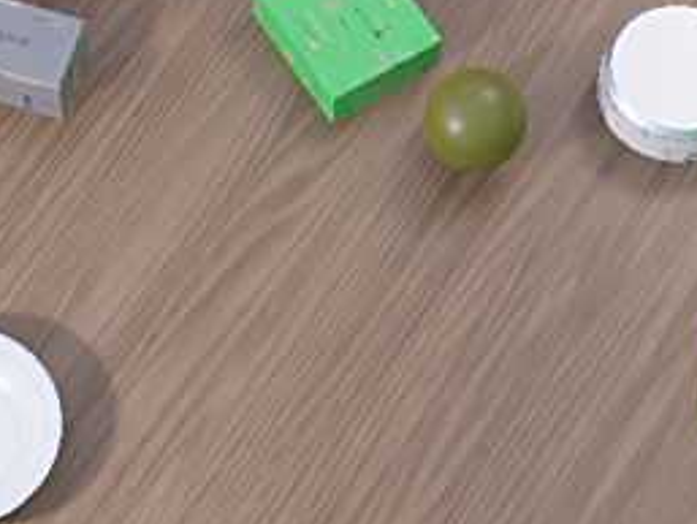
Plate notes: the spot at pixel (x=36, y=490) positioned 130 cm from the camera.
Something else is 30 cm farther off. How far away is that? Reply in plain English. That comes to 160 cm.
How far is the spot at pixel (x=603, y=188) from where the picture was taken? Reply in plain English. In camera coordinates, the spot at pixel (x=603, y=188) has a depth of 139 cm.
